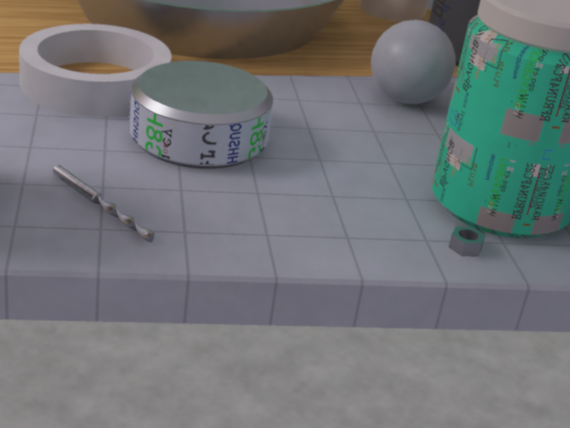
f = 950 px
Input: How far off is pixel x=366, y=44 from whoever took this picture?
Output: approx. 757mm
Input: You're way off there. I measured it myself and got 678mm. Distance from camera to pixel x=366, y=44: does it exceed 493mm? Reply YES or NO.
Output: YES
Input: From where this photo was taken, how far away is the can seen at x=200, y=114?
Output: approx. 477mm
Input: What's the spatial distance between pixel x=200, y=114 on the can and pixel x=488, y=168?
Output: approx. 143mm
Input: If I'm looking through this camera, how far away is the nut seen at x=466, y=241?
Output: approx. 449mm
